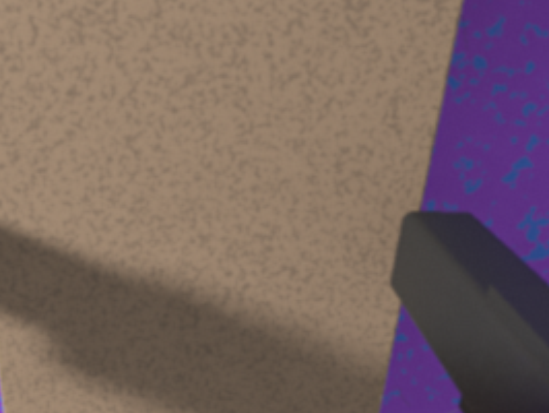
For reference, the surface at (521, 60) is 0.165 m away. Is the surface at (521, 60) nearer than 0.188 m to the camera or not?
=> yes
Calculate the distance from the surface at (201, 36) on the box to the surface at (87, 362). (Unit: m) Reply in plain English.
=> Straight line: 0.074 m.
